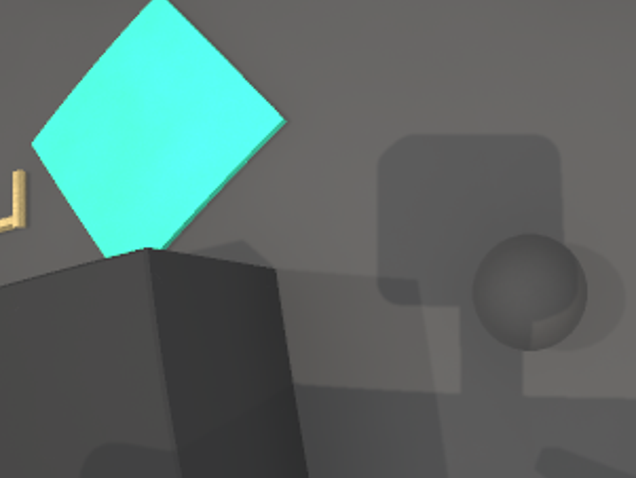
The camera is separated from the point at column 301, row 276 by 18.7 cm.
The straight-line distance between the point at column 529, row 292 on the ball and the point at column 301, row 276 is 7.5 cm.
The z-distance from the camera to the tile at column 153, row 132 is 20.7 cm.
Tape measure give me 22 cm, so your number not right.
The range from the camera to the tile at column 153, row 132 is 22 cm.
